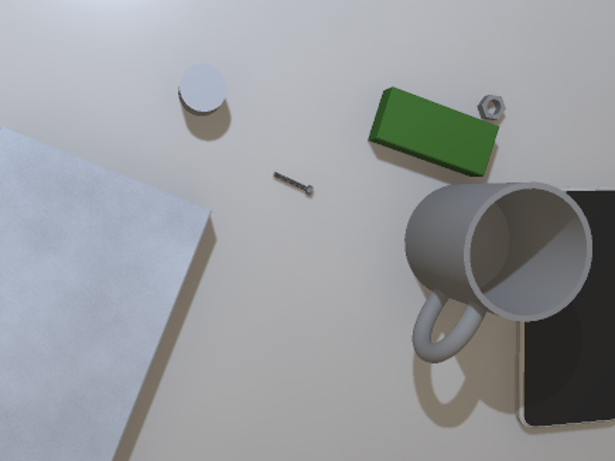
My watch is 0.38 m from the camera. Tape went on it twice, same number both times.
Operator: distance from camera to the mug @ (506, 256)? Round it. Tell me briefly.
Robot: 0.41 m, roughly.
